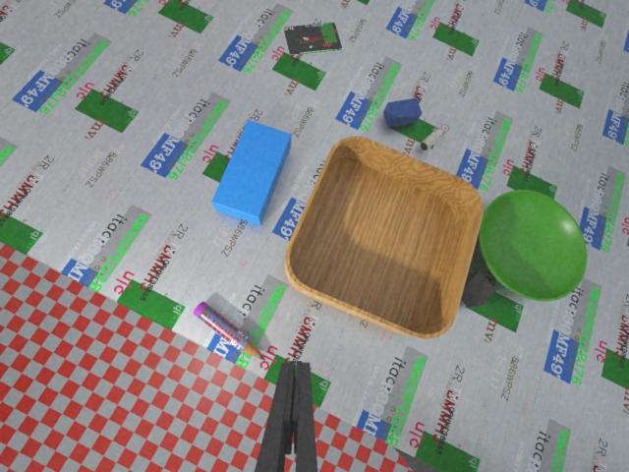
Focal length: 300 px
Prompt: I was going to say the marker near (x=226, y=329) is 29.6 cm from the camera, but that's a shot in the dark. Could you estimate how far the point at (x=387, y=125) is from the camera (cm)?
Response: 45.4

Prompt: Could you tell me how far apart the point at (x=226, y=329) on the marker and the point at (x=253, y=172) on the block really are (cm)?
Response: 19.2

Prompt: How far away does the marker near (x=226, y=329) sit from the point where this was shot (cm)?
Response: 34.6

